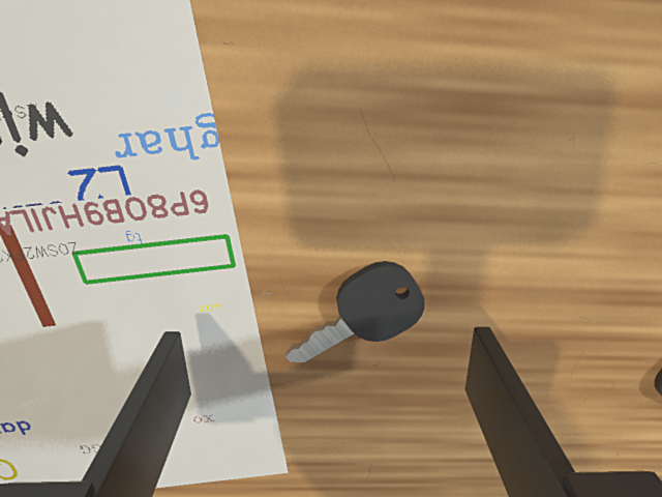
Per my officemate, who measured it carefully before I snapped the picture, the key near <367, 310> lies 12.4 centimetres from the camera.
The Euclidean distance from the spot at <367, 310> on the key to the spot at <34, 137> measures 9.2 centimetres.
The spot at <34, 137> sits 10.2 centimetres from the camera.
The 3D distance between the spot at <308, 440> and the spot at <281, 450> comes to 1 centimetre.
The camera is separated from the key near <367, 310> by 12.4 centimetres.
